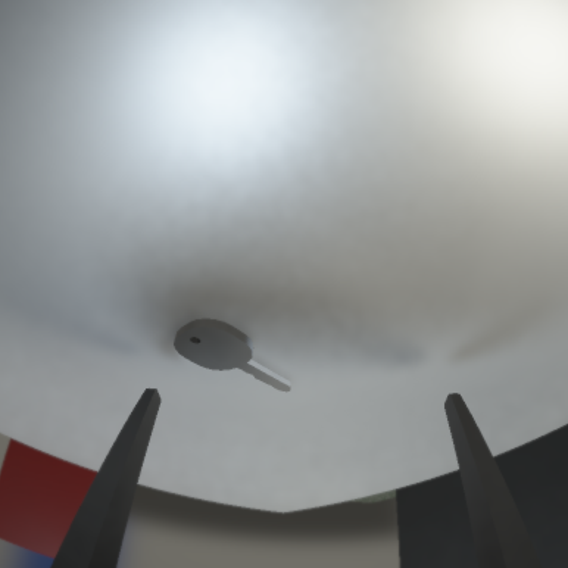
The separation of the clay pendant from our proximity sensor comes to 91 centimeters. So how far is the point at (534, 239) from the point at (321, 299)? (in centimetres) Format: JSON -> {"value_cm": 6.8}
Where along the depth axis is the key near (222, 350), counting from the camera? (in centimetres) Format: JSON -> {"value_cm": 13.1}
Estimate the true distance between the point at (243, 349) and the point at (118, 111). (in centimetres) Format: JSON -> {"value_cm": 8.8}
